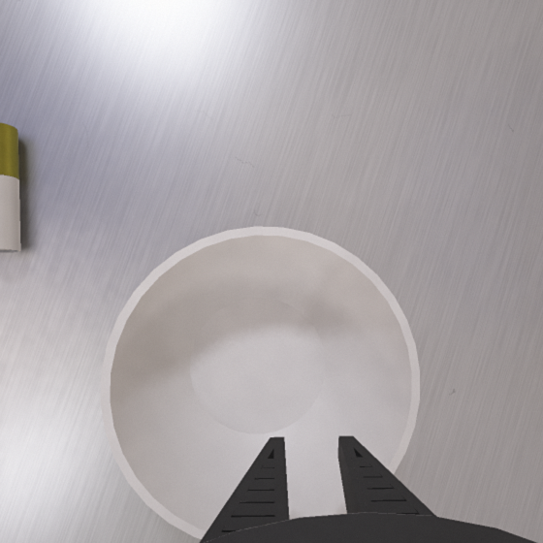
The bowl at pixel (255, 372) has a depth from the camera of 183 mm.
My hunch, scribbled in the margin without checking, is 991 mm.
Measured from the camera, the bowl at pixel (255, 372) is 183 mm away.
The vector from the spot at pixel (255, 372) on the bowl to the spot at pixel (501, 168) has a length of 147 mm.
